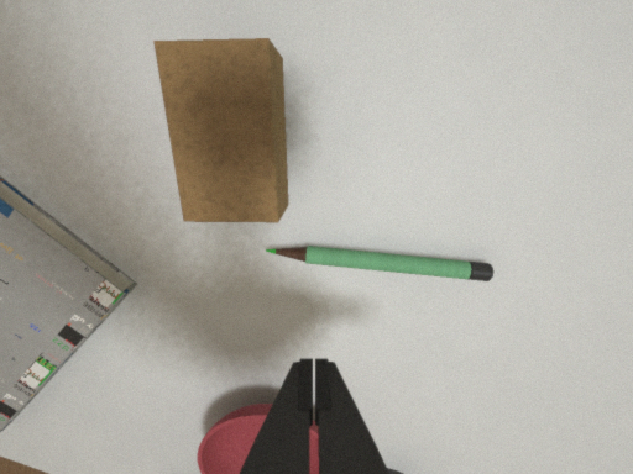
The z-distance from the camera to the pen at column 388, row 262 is 6.7 inches.
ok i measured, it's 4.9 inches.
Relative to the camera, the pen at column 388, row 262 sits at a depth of 4.9 inches.
